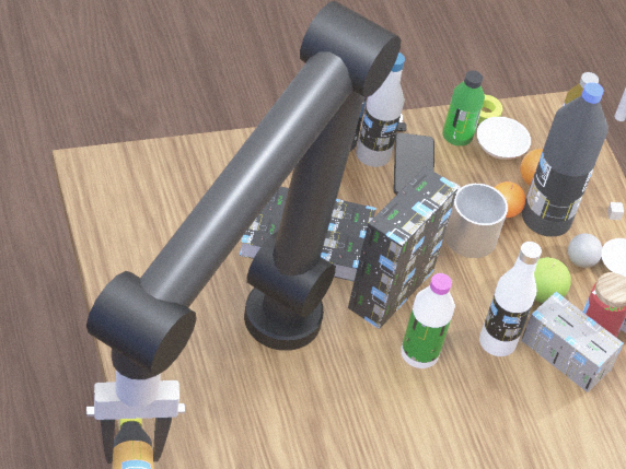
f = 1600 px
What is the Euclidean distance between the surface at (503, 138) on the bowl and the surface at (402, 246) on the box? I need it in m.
roughly 0.53 m

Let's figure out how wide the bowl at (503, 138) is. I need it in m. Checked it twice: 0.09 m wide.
0.09 m

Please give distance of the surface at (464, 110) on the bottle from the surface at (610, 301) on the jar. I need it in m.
roughly 0.45 m

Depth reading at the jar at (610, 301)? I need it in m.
roughly 2.39 m

